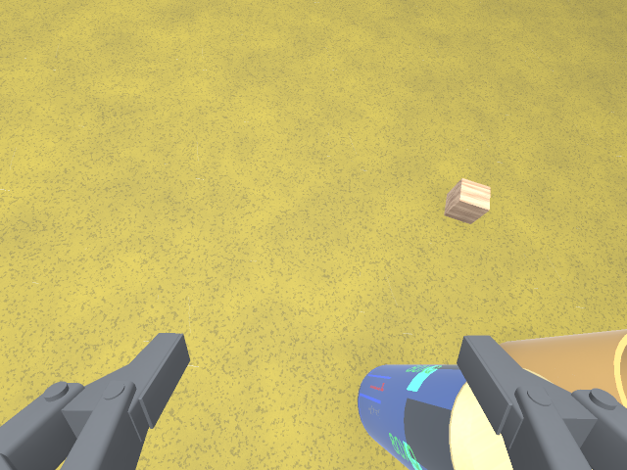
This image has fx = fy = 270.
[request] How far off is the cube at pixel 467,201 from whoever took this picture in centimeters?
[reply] 25.8 cm
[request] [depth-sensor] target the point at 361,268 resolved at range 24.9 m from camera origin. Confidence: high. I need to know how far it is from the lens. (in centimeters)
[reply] It looks closer to 24.9 cm, so I'd double-check that 24.9 m.
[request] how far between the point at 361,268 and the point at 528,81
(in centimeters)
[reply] 41 cm
